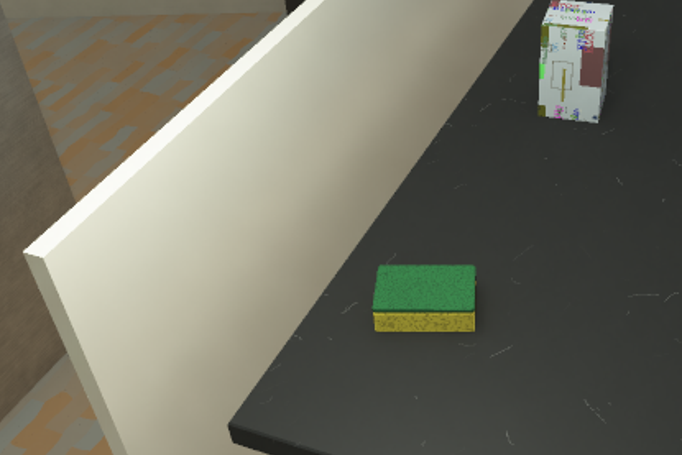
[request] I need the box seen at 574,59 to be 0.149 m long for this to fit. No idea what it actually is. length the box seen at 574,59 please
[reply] 0.141 m.
